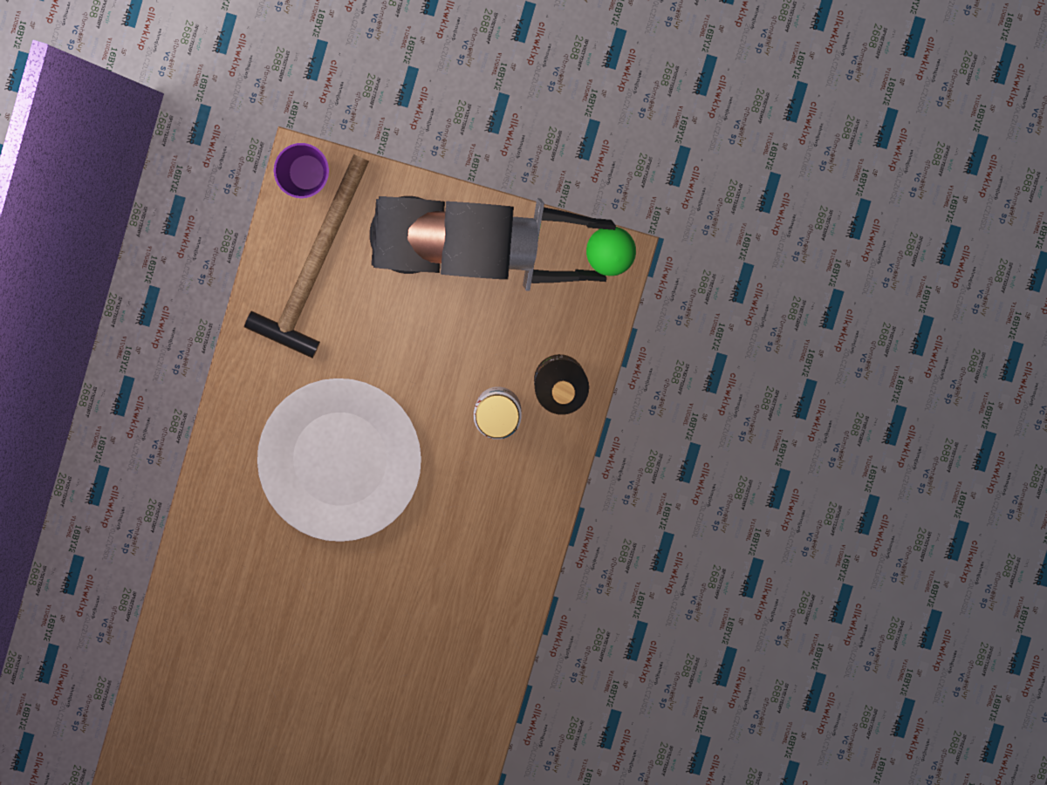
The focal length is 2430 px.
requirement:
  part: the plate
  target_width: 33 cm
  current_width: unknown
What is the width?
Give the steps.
Distance from the camera ~ 356.1 cm
Opposite edges: (266, 496), (411, 423)
Size in the image = sqrt((411 - 266)**2 + (496 - 423)**2) = 162 px
True size = distance from the camera * size in the image / focal length = 356.1 * 162 / 2430 = 23.7 cm
